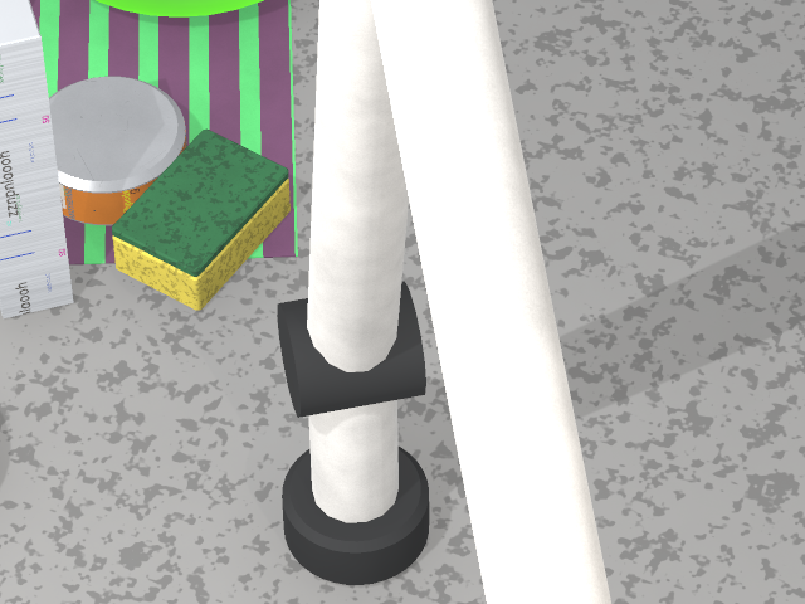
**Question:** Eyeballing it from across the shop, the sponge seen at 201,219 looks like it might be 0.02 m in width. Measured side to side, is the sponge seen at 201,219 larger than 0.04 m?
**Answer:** Yes

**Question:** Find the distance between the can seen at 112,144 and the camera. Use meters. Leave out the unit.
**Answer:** 1.94

